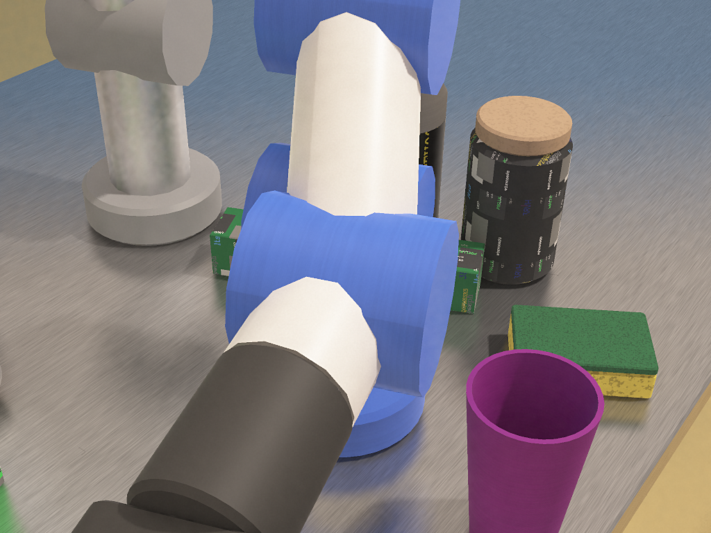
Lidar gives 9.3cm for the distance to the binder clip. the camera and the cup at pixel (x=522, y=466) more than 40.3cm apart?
yes
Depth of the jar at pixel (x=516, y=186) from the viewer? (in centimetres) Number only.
70.8
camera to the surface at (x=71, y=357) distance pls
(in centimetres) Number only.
69.1
